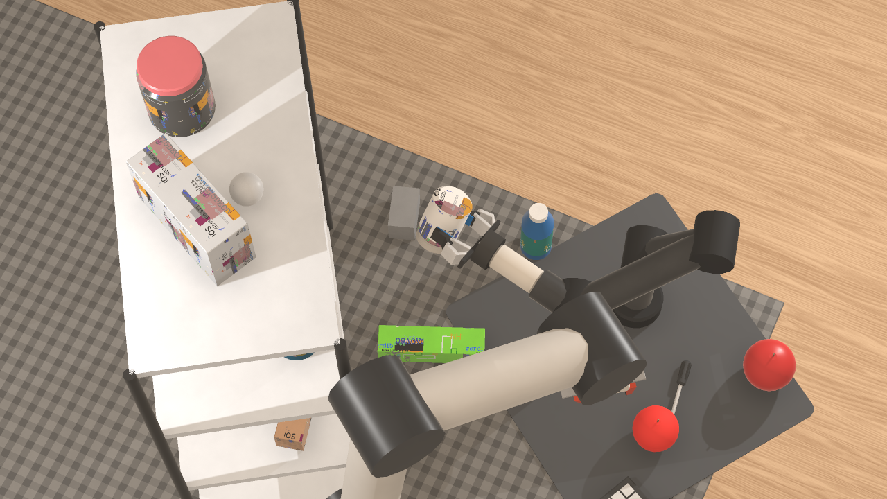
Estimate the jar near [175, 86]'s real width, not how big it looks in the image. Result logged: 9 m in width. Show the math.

9 m can't be right, so I'll go by the picture.
Distance from the camera ≈ 226.9 cm
Endpoints: (142, 96), (208, 76)
Apparent size = sqrt((208 - 142)^2 + (96 - 76)^2) = 69 px
Focal length ≈ 1830 px
Real size = distance from the camera * apparent size / focal length = 226.9 * 69 / 1830 = 8.6 cm
